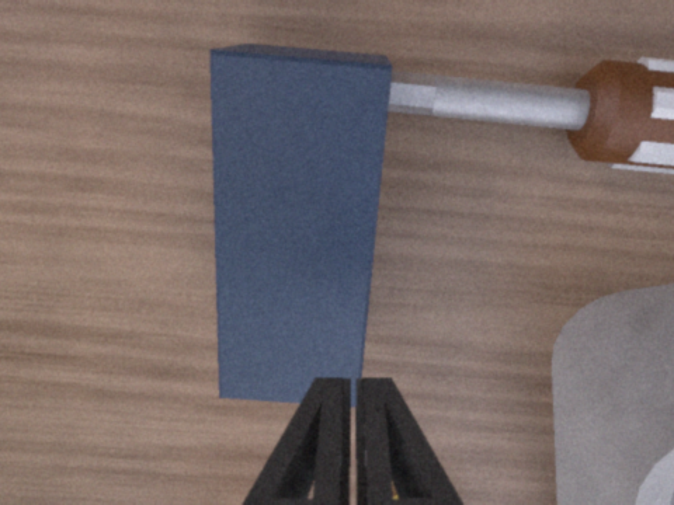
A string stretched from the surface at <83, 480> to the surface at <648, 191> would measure 191 millimetres.
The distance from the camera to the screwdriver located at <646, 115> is 105 millimetres.
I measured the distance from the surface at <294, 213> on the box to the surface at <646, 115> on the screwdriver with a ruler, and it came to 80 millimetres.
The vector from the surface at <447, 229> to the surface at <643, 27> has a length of 70 millimetres.
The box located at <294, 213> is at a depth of 115 millimetres.
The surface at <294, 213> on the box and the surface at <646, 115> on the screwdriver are 80 millimetres apart.
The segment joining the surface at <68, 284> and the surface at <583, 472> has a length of 162 millimetres.
